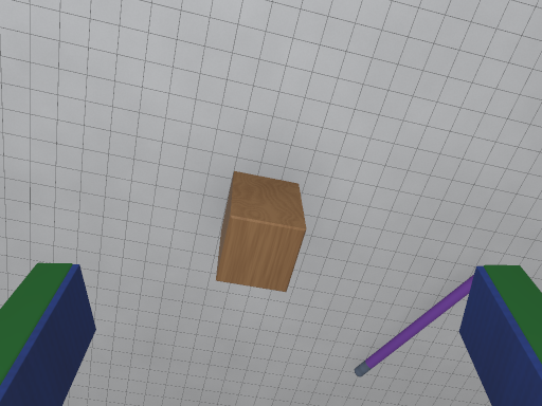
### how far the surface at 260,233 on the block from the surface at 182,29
~10.7cm.

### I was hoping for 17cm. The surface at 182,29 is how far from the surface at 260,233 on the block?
~10.7cm.

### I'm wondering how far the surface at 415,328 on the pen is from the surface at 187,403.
~18.3cm.

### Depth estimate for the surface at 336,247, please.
~30.4cm.

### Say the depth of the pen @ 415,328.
~33.2cm.

